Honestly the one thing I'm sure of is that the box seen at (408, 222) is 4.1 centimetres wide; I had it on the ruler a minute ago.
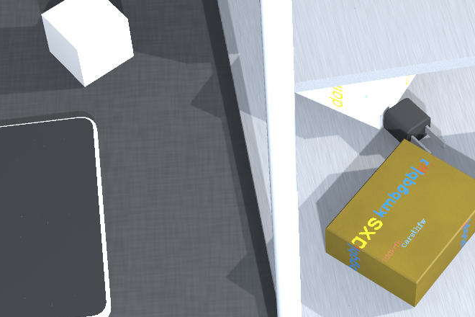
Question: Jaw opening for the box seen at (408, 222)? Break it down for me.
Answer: Real size = 4.1 cm (as stated)
So the width is 4.1 cm.
